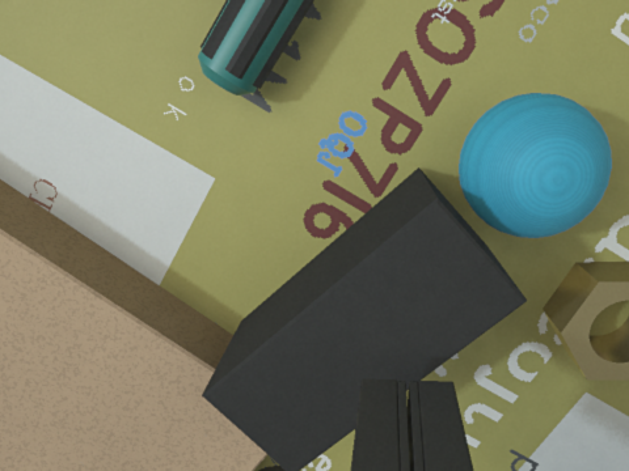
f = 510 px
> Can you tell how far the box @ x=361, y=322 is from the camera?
0.12 meters
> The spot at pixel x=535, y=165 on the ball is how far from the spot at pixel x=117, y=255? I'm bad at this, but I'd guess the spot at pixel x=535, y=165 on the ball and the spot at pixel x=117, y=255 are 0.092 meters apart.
0.13 meters
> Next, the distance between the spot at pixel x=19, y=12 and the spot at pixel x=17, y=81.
0.019 meters
